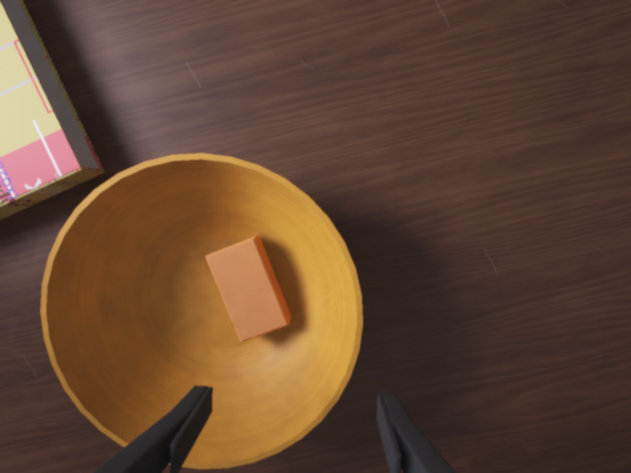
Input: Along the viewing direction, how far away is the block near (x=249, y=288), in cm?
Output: 23.3 cm
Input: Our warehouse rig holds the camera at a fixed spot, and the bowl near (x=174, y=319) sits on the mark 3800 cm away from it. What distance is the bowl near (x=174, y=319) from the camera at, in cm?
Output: That 3800 cm doesn't fit this picture. I'd estimate 25.8 cm.
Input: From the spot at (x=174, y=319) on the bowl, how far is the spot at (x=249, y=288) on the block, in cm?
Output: 6.4 cm
